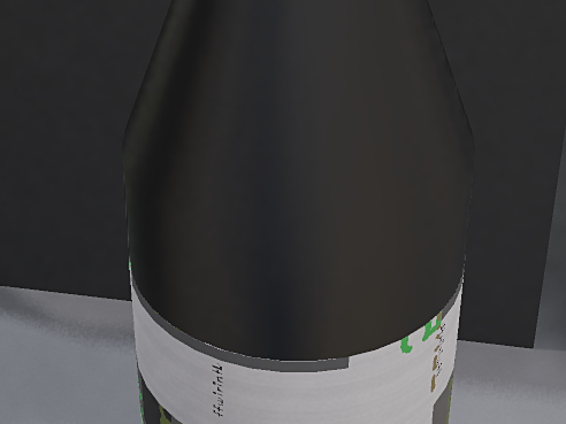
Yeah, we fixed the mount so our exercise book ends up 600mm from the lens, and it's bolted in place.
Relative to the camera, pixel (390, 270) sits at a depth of 249mm.
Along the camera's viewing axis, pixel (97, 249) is 433mm out.
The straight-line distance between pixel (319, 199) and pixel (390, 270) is 19mm.
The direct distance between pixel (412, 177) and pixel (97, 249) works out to 203mm.
